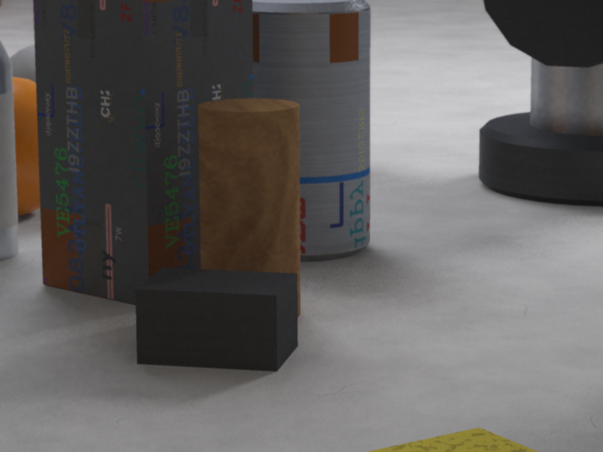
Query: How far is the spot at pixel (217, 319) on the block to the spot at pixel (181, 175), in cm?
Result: 11.6
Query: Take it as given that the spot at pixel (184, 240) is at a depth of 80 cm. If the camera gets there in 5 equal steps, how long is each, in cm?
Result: 16
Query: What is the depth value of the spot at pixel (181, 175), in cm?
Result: 79.3
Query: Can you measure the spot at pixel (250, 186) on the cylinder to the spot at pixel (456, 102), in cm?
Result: 69.9
